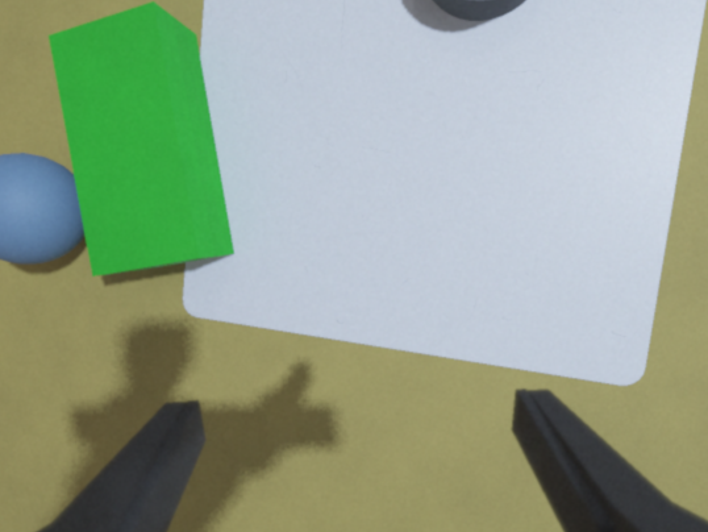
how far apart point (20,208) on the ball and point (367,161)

approx. 16.4 cm

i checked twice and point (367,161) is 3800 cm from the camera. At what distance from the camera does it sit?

That 3800 cm doesn't fit this picture. I'd estimate 21.9 cm.

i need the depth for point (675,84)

approx. 19 cm

